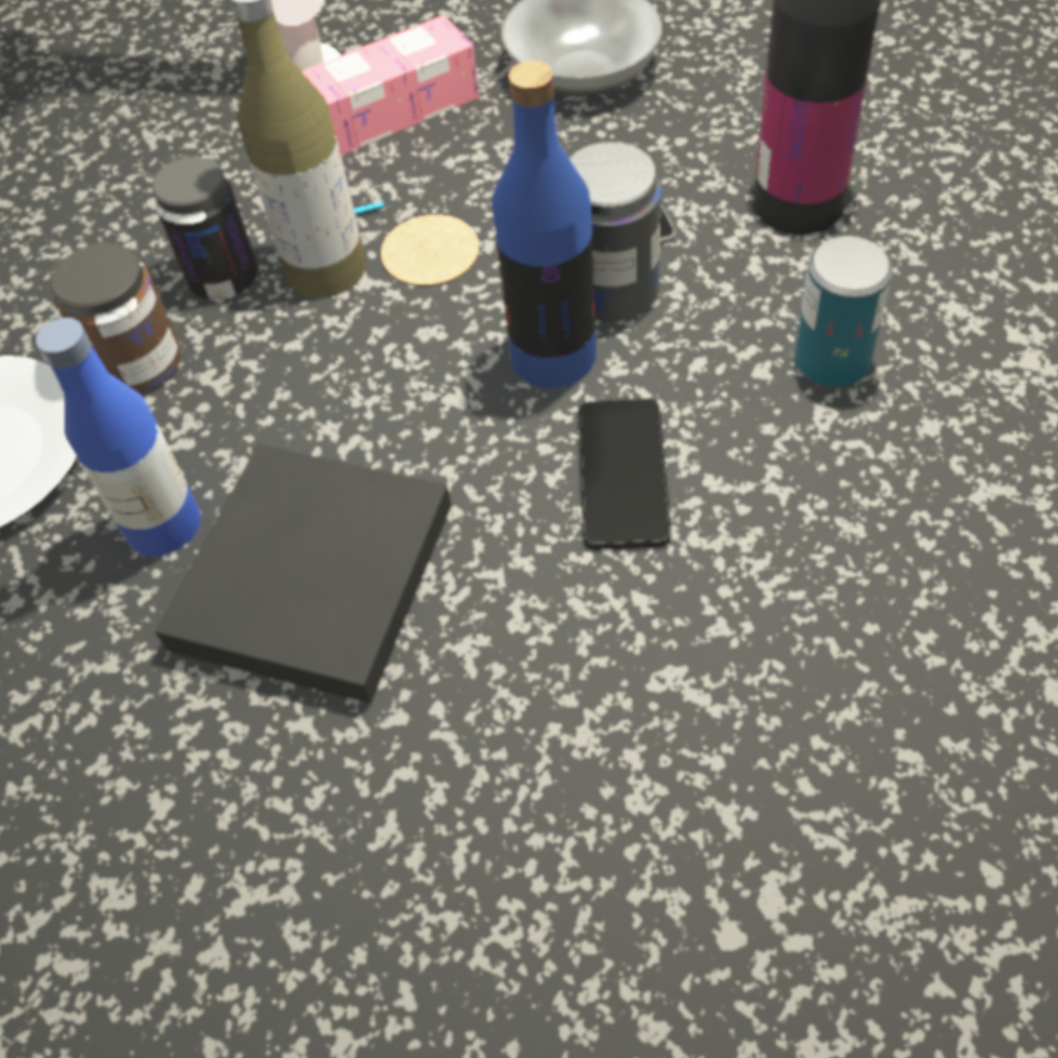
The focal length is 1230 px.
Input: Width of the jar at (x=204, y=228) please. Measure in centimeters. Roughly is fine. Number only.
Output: 7
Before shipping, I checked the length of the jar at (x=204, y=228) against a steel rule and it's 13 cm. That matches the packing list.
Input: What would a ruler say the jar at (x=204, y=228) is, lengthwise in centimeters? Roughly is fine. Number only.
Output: 13
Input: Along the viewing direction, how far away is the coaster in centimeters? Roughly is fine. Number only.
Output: 115
